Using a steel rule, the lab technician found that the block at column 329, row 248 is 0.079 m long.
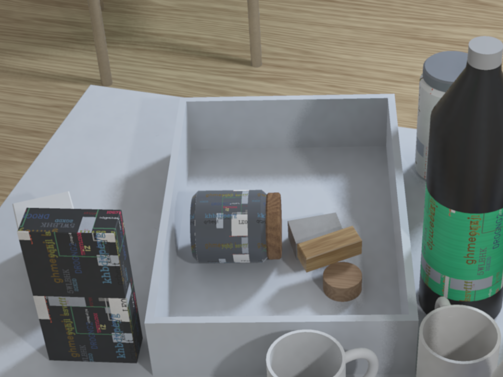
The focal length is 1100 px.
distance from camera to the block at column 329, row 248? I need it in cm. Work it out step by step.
Real size = 7.9 cm, as given
Edge pixels: (299, 259), (361, 238)
Size in pixels = sqrt((361 - 299)^2 + (259 - 238)^2) = 65 px
Depth = focal length * real size / size in pixels = 1100 * 7.9 / 65 = 133.7 cm
